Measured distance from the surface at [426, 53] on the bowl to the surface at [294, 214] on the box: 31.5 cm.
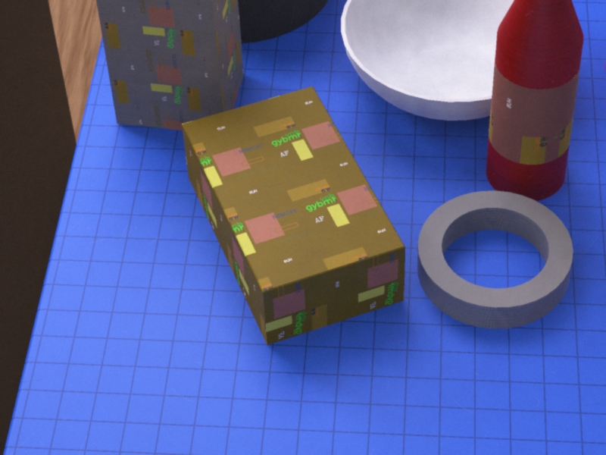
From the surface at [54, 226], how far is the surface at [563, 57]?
168.8 cm
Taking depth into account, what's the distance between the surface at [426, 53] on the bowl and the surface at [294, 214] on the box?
31.5 cm
